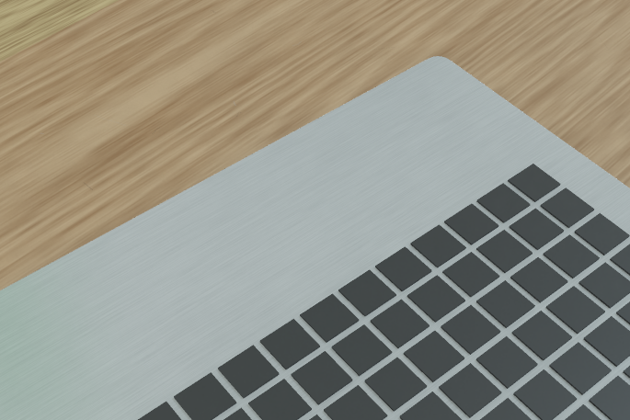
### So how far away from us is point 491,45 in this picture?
0.514 m.

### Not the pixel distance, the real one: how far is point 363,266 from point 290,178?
0.058 m.

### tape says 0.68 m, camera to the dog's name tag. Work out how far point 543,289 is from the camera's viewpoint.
0.39 m.

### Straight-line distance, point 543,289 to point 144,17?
0.266 m.

